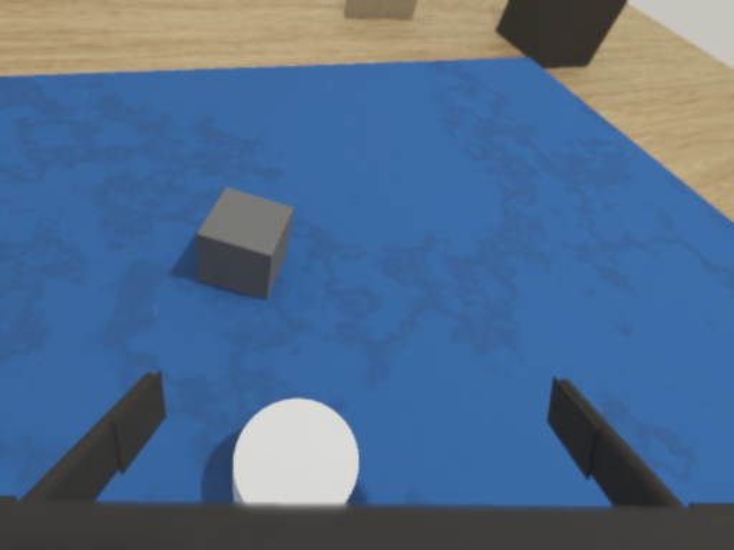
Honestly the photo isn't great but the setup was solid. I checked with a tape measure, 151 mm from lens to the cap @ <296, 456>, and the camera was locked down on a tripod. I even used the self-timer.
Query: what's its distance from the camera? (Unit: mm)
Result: 151
